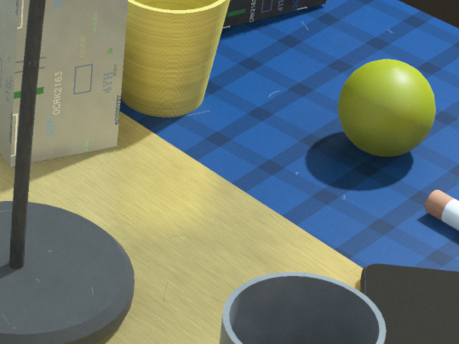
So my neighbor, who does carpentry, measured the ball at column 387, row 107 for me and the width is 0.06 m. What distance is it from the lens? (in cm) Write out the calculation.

Physical size ≈ 6.0 cm (your figure)
Edge pixels: (338, 108), (435, 108)
Size in the image = 435 - 338 = 97 px
Focal length ≈ 2340 px
Depth = focal length · physical size / size in the image = 2340 · 6.0 / 97 = 144.7 cm
